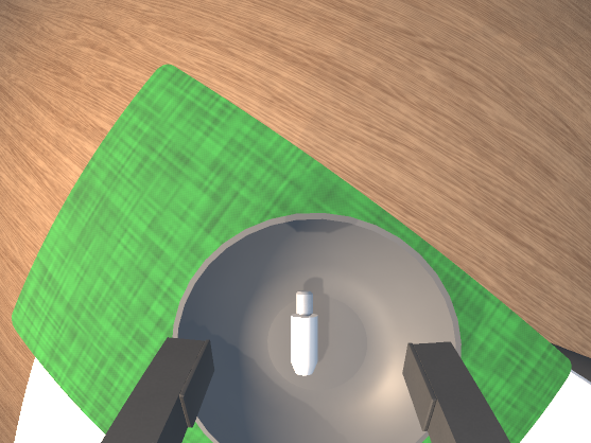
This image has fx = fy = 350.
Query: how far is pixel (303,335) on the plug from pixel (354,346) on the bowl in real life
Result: It's about 3.5 centimeters.
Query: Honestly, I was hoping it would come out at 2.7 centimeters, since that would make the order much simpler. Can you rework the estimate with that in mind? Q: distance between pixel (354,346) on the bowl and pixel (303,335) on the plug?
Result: Around 3.5 centimeters, point to point.
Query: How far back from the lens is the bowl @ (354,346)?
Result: Around 19.5 centimeters.
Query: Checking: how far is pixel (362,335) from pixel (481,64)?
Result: Straight line: 131.3 centimeters.
